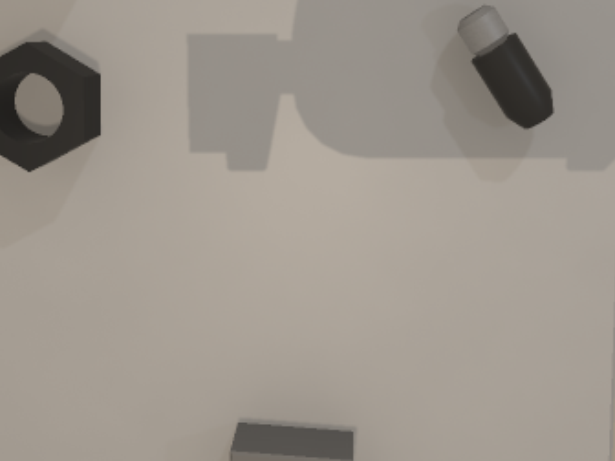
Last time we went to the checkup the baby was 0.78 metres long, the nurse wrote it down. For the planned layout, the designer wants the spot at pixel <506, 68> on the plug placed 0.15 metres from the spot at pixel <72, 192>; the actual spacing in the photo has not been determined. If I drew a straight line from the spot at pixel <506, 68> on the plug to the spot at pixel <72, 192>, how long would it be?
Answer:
~0.164 metres.
